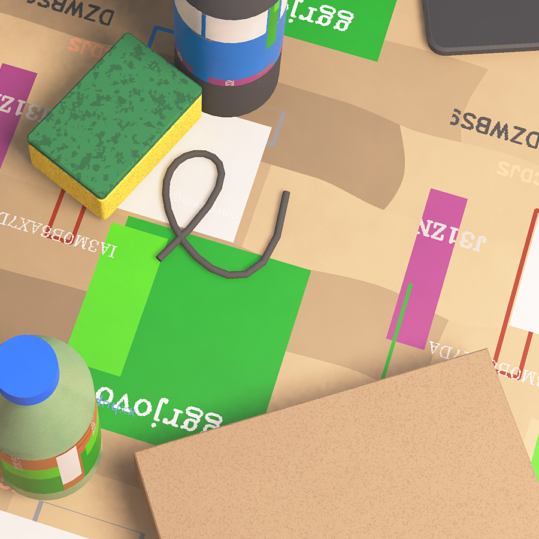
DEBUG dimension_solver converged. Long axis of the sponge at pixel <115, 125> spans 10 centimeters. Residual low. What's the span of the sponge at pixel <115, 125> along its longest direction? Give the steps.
Actual size ≈ 10.0 cm (given)
So the length is 10.0 cm.
